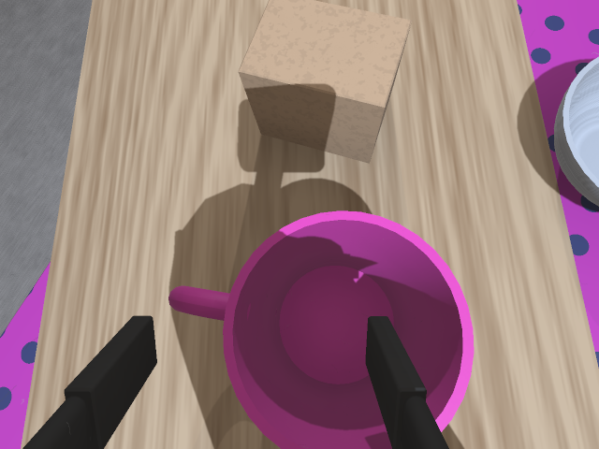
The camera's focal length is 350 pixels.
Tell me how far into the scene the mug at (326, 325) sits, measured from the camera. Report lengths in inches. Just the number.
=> 8.1
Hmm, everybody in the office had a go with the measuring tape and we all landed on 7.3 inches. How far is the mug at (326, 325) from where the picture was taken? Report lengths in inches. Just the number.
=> 7.3
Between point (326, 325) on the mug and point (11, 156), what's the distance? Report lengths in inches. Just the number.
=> 40.8
